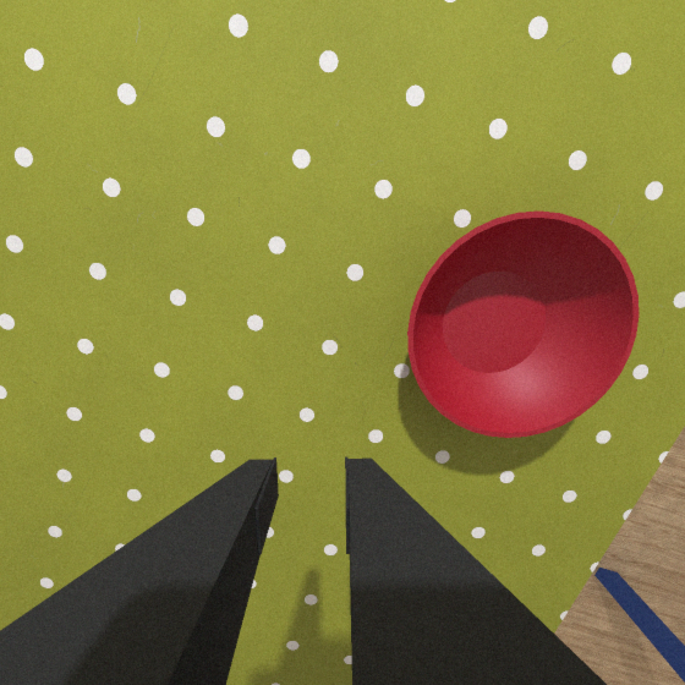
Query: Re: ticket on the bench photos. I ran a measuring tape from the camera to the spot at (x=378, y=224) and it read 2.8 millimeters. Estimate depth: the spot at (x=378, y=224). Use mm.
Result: 2.8 millimeters can't be right. It looks like about 185 millimeters.
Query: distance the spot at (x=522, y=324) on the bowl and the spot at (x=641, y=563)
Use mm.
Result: approx. 1817 millimeters
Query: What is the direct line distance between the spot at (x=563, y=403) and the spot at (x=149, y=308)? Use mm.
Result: approx. 256 millimeters
